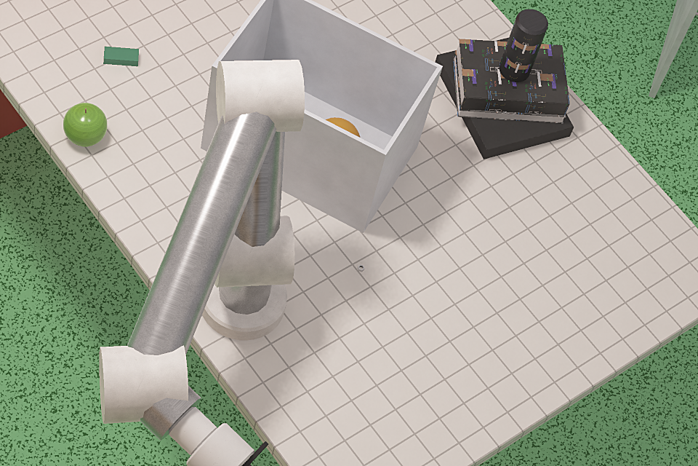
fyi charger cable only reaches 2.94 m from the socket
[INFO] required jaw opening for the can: 0.05 m
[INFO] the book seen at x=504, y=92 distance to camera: 2.93 m
